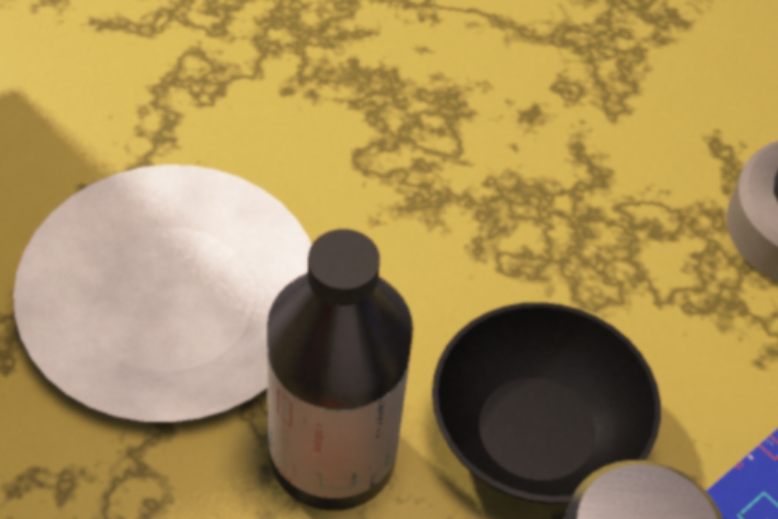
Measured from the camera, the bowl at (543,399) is 31 in away.
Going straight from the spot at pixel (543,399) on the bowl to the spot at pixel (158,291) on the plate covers 8.4 in.
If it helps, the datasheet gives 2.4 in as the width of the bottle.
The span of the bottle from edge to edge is 2.4 in.
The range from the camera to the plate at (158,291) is 31.8 in.
